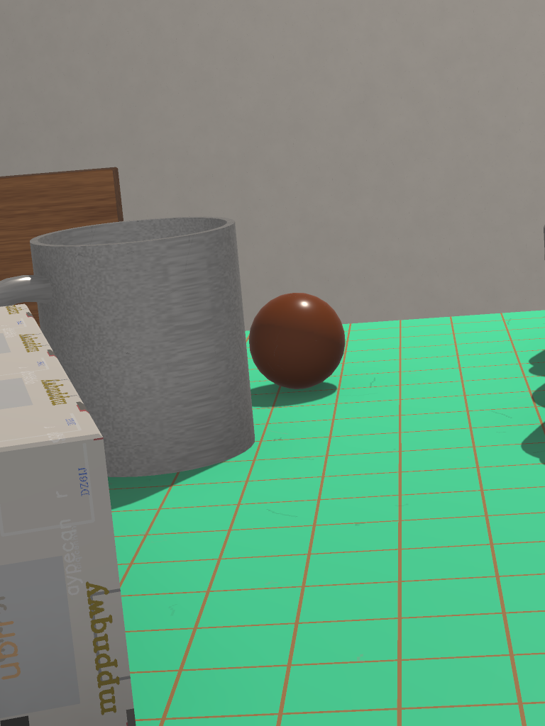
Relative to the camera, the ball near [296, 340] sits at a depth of 638 millimeters.
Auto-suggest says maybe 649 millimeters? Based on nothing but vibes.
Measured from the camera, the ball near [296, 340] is 638 millimeters away.
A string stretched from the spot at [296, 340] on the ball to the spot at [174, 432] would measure 112 millimeters.
